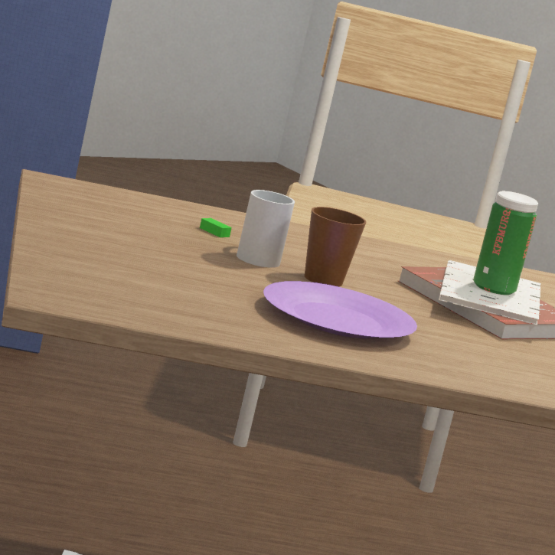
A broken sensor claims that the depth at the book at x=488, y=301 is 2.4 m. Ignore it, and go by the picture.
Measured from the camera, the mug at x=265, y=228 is 3.1 m away.
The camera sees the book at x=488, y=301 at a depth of 3.1 m.
